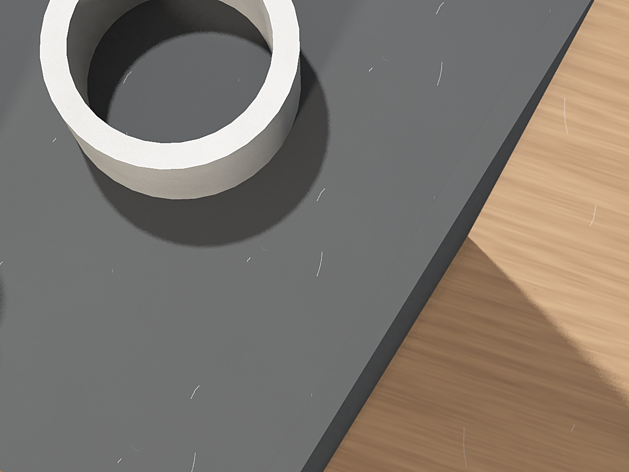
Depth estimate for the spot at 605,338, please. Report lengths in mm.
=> 1120 mm
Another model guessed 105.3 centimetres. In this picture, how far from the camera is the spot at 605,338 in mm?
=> 1120 mm
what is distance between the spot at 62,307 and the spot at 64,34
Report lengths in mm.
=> 105 mm
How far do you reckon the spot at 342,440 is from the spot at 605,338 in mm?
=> 227 mm
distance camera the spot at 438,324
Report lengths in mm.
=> 1122 mm
